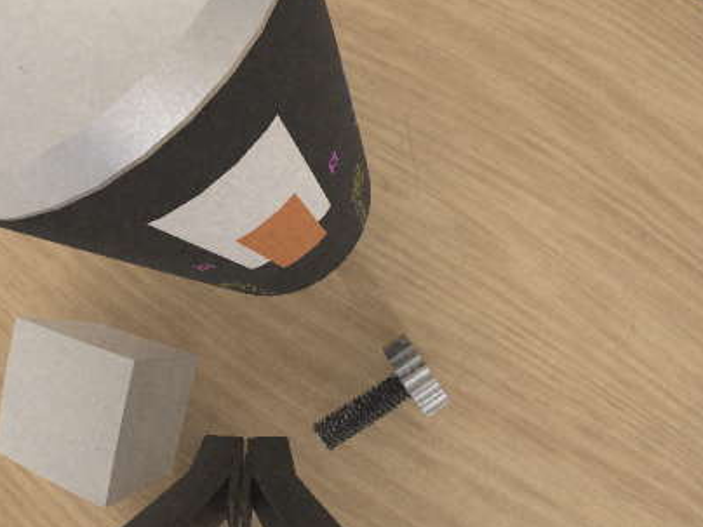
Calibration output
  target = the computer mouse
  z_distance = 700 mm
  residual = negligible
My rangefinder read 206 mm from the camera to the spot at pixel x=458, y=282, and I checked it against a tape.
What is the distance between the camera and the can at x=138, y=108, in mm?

Depth: 56 mm.

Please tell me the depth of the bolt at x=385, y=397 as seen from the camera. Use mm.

183 mm.

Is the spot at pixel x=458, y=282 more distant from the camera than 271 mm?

No.

